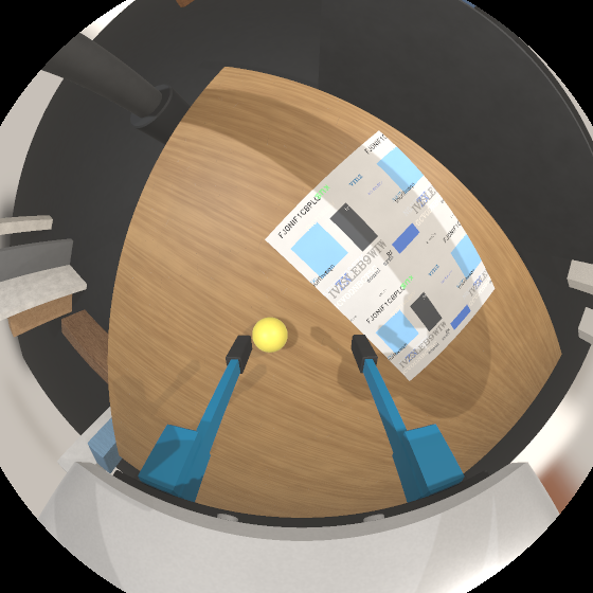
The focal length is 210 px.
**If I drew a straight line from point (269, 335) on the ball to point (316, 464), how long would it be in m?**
0.335 m

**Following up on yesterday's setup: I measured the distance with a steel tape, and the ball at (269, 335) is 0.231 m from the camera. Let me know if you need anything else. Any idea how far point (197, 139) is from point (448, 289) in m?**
0.407 m

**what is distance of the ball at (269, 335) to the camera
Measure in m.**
0.231 m

